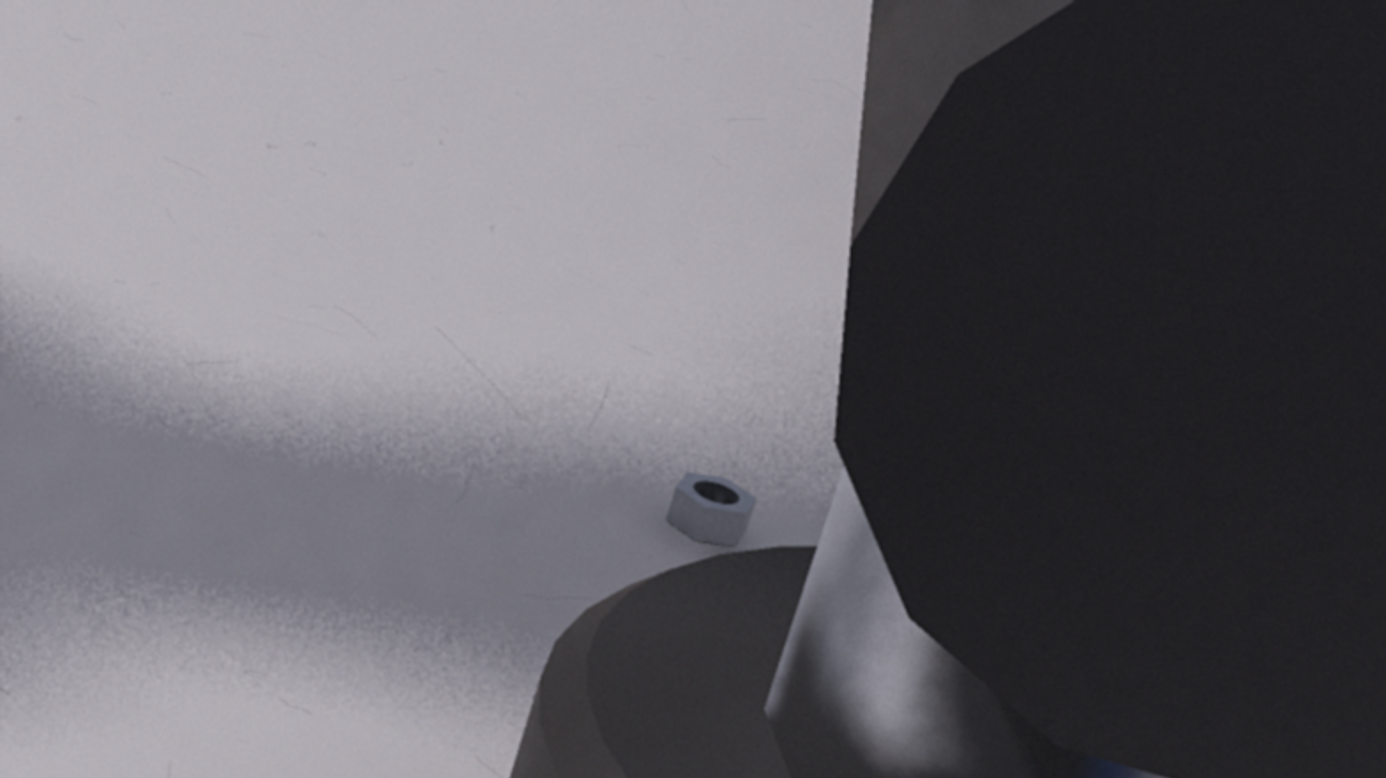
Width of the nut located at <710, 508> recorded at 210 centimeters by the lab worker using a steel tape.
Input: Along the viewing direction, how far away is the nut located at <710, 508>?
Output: 66.4 centimeters
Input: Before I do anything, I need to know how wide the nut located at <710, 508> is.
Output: 210 centimeters can't be right. It looks like about 1 centimeter.
